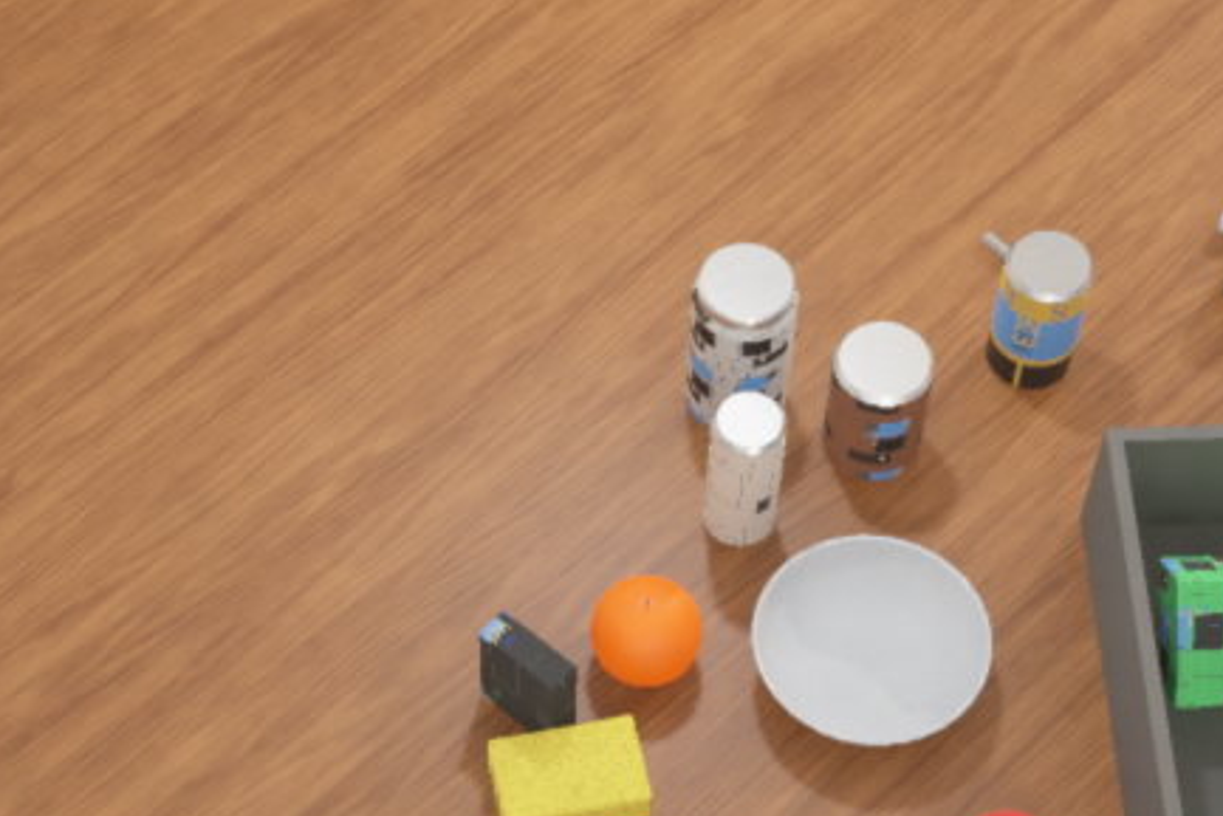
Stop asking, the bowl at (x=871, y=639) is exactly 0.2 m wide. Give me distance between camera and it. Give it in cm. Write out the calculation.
Physical span ≈ 20.0 cm (your figure)
Edges: (752, 640), (989, 640)
Span in the image = 989 − 752 = 237 px
Focal length ≈ 3060 px
Depth = focal length × physical span ÷ span in the image = 3060 × 20.0 ÷ 237 = 258.2 cm
